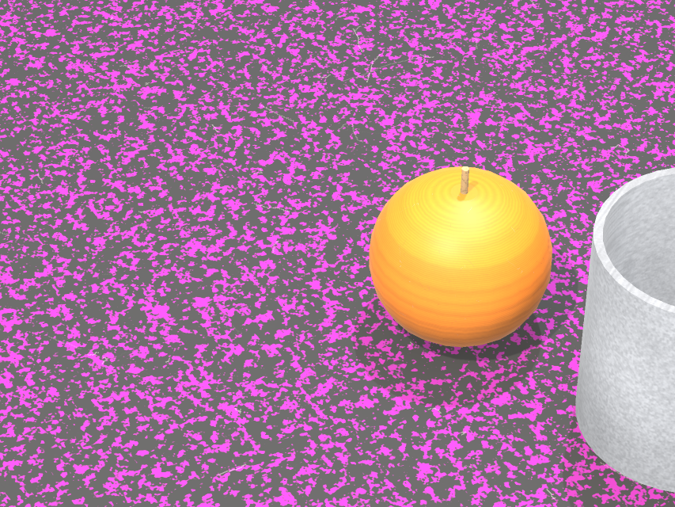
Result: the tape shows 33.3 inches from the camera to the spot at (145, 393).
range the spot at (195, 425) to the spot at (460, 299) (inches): 3.9
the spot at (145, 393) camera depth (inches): 33.3
